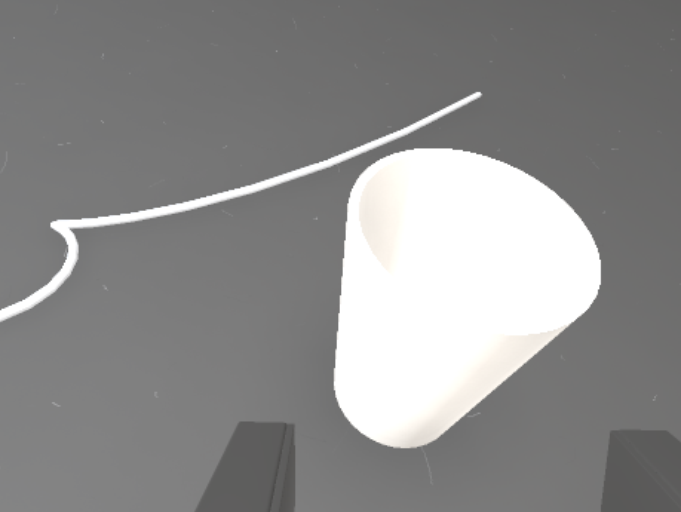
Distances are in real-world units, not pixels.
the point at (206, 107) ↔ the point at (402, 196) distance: 20 centimetres
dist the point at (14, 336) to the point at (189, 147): 14 centimetres
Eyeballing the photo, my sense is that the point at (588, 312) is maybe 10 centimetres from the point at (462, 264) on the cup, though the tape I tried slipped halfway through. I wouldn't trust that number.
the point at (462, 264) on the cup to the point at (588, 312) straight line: 11 centimetres
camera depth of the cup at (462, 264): 21 centimetres
